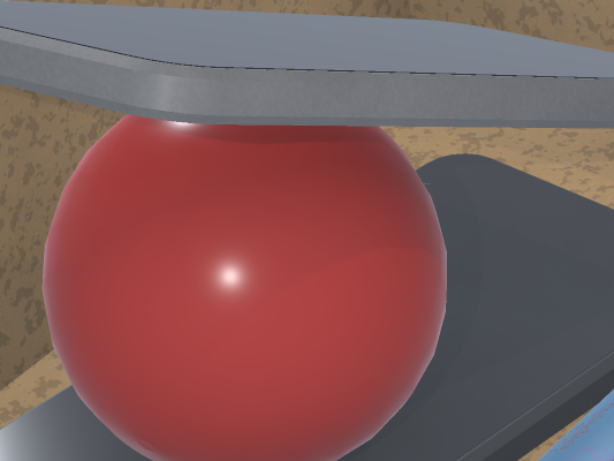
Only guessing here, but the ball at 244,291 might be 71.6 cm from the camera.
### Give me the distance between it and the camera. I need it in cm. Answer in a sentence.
Measured from the camera, the ball at 244,291 is 54.6 cm away.

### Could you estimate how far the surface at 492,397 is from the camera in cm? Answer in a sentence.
The depth of the surface at 492,397 is 60.3 cm.

